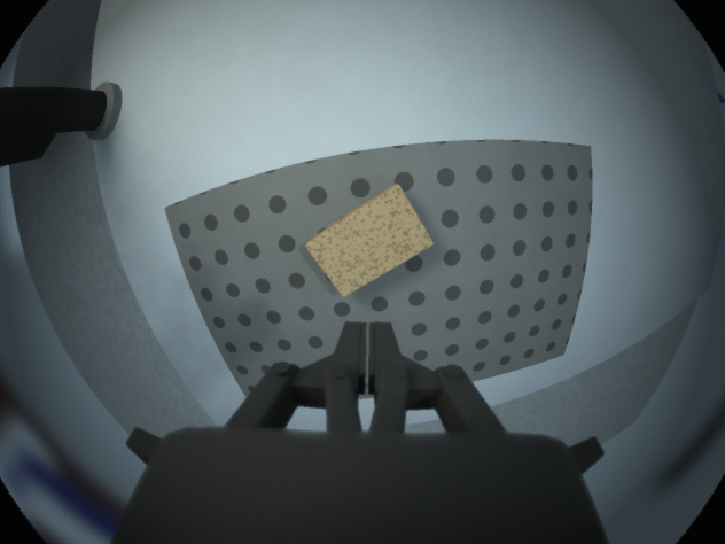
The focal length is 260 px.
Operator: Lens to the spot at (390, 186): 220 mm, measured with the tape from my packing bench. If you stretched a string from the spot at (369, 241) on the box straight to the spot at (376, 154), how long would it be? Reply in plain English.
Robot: 78 mm
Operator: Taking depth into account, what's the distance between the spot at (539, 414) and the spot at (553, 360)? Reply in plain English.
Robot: It comes to 2009 mm.
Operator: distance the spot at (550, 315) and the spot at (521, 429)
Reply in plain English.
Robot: It comes to 2175 mm.
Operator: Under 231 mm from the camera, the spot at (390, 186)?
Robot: Yes
